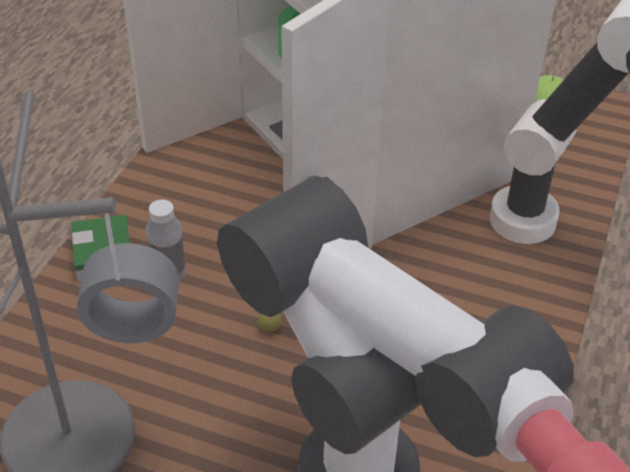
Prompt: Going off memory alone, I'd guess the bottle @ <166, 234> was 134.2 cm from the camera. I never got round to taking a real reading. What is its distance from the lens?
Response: It's roughly 128.2 cm from the lens.

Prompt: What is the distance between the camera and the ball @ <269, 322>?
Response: Depth: 126.4 cm.

